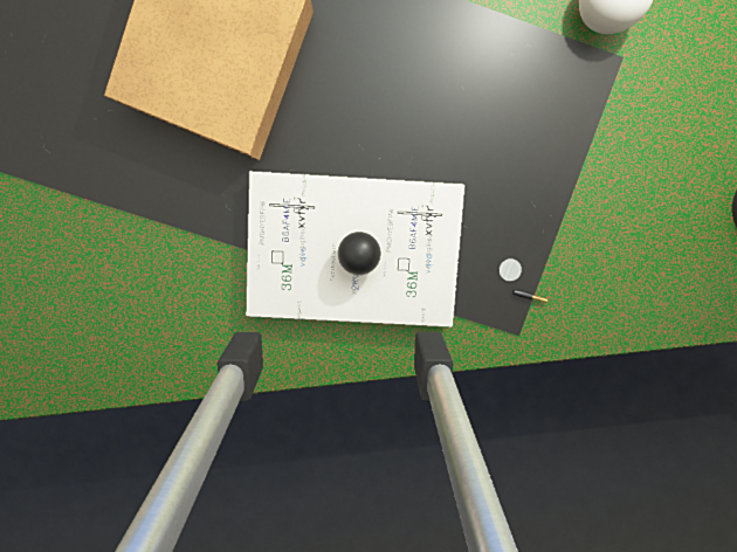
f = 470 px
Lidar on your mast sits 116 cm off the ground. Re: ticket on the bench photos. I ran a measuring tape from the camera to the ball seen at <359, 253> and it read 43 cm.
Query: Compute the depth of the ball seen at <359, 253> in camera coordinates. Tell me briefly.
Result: Along the camera's viewing axis, the ball seen at <359, 253> is 43 cm out.
